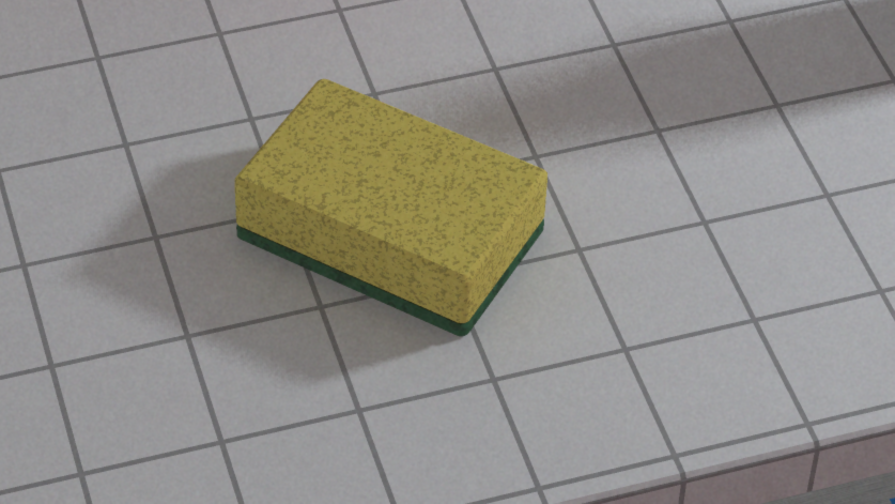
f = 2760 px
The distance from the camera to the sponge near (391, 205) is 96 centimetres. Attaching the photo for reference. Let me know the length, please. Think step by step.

Depth ~ 96.0 cm (as stated)
Opposite edges: (262, 146), (520, 261)
Apparent size = sqrt((520 - 262)**2 + (261 - 146)**2) = 282 px
Physical size = depth * apparent size / focal length = 96.0 * 282 / 2760 = 9.8 cm
